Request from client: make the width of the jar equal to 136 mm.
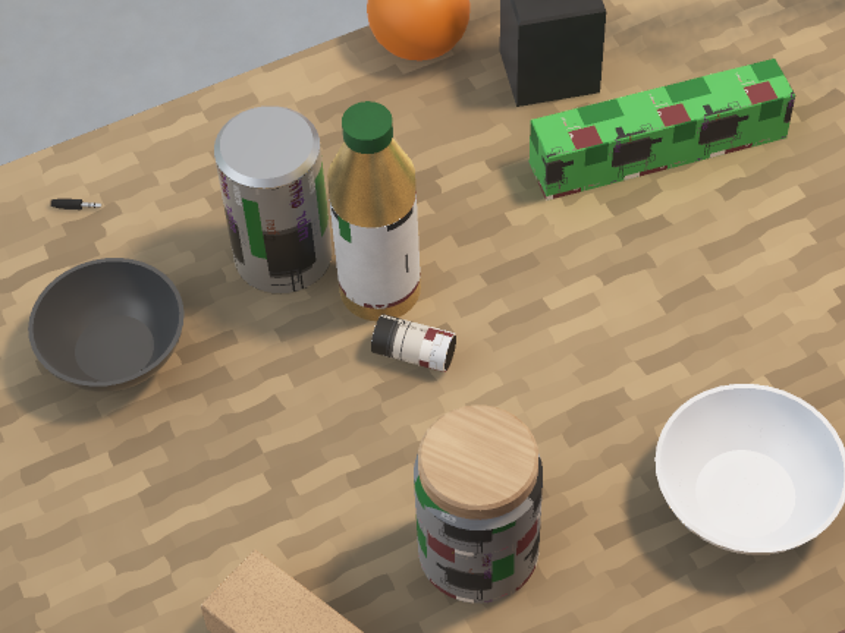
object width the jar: 70 mm
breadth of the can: 64 mm
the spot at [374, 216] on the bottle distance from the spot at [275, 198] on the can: 66 mm
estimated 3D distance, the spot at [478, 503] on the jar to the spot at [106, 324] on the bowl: 332 mm
